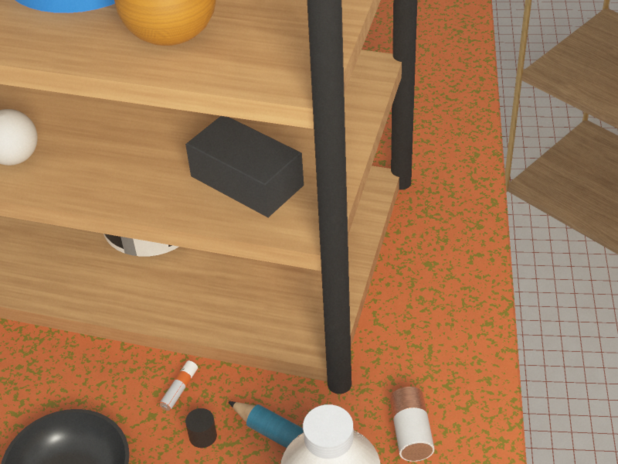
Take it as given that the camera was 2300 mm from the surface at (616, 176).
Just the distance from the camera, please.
2300 mm.
